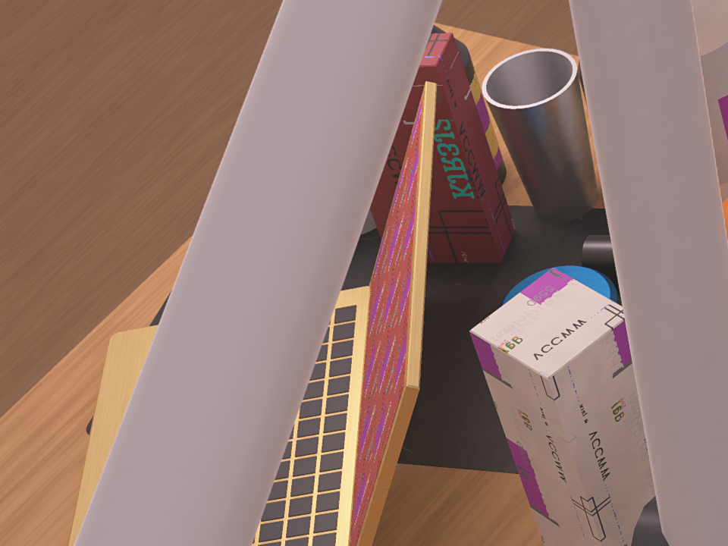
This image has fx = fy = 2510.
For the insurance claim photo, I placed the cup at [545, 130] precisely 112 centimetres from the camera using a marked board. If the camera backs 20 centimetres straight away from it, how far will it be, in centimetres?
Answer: 132 centimetres
